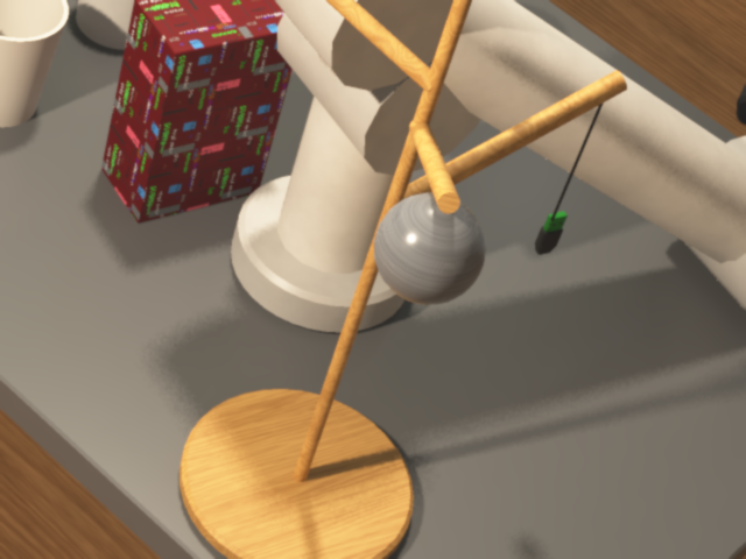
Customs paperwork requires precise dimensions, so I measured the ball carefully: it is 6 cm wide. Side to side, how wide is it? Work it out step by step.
Real span: about 6.0 cm (as stated)
Answer: 6.0 cm
